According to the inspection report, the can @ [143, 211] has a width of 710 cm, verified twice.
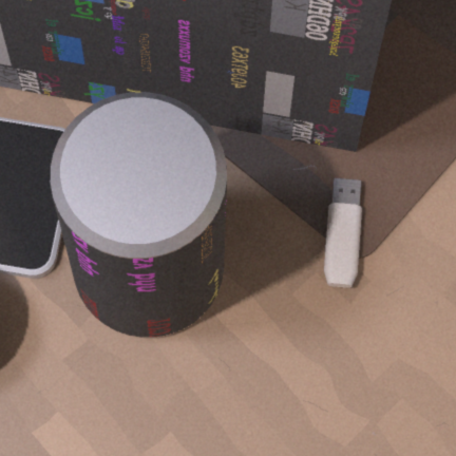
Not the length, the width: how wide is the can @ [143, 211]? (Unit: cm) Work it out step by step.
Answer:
710 cm can't be right, so I'll go by the picture.
Depth ≈ 63.0 cm
Endpoints: (57, 214), (225, 214)
Span in the image = 225 − 57 = 168 px
Focal length ≈ 1690 px
Real span = depth × span in the image ÷ focal length = 63.0 × 168 ÷ 1690 = 6.3 cm
